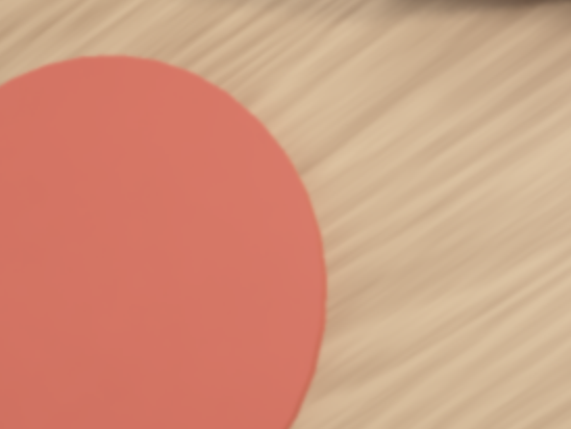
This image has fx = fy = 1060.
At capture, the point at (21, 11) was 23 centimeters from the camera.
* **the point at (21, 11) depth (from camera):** 23 centimeters
